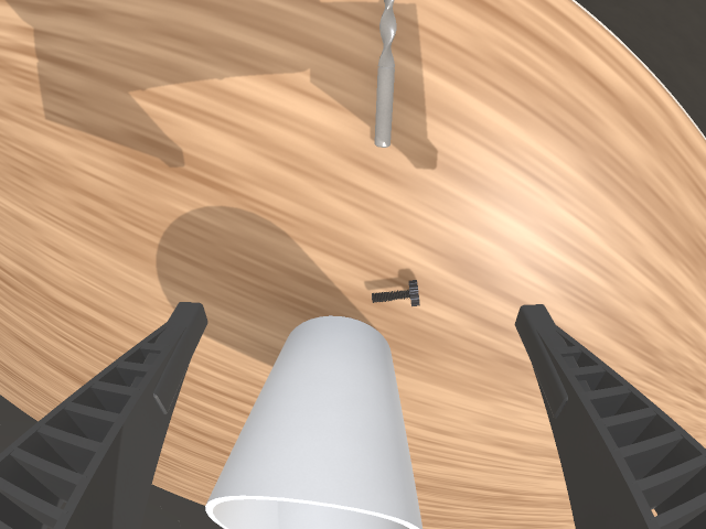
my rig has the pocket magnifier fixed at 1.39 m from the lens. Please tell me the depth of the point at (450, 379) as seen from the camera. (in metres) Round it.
0.21 m

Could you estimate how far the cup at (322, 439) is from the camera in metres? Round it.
0.11 m

